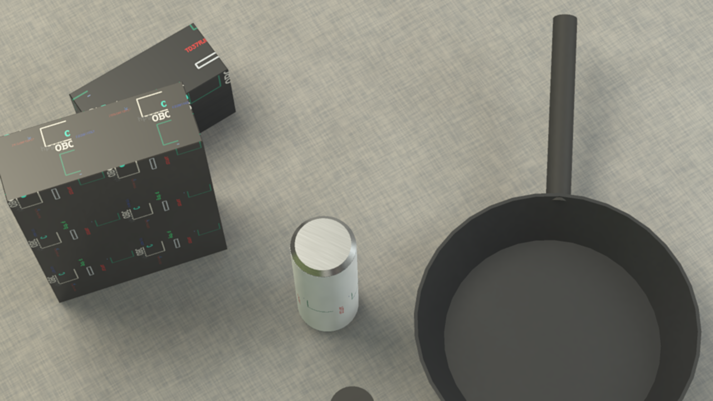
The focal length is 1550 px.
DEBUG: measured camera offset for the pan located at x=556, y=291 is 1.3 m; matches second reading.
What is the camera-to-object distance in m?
1.3
